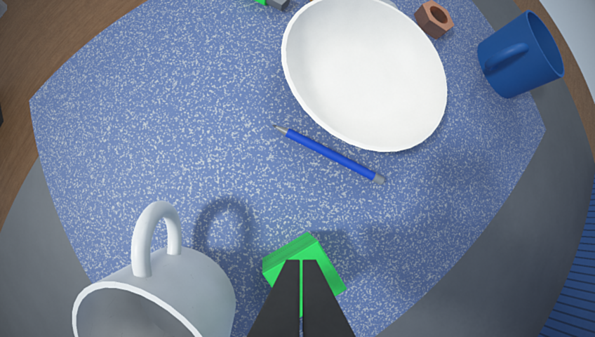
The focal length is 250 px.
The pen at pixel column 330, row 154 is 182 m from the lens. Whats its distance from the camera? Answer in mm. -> That 182 m doesn't fit this picture. I'd estimate 182mm.
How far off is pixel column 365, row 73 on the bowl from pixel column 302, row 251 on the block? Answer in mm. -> About 153mm apart.
